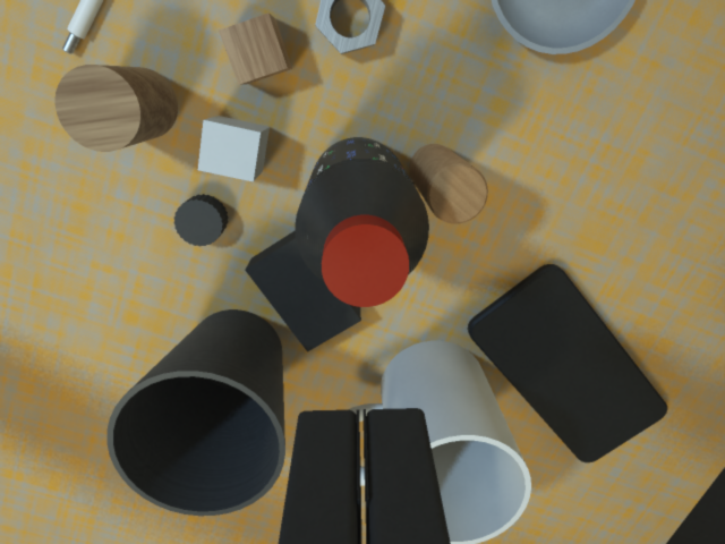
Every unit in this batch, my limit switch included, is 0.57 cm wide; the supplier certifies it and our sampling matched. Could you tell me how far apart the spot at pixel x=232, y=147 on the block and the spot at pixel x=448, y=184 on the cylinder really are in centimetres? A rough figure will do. 11 cm.
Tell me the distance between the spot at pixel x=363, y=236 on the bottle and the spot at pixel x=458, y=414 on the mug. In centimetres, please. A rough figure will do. 14 cm.
